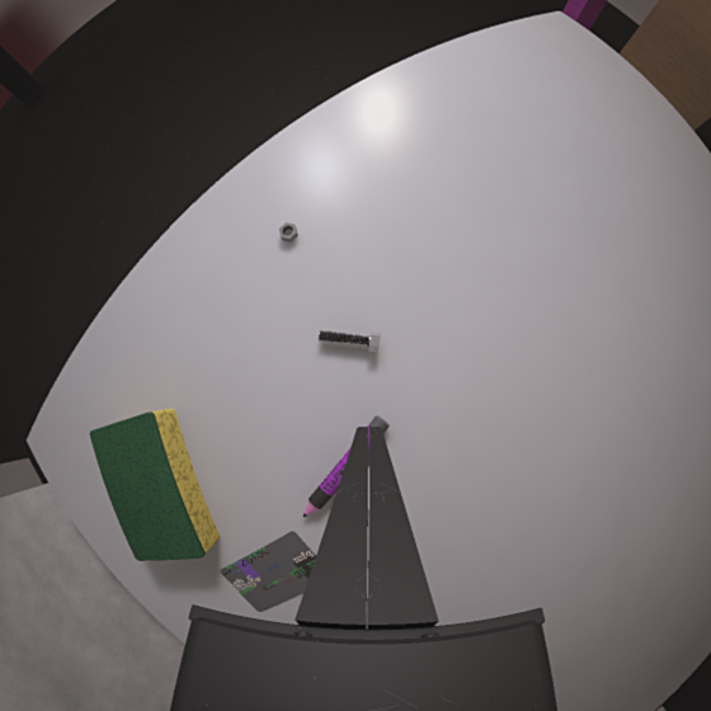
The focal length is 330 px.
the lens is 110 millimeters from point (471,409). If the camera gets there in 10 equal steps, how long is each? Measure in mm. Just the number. 11
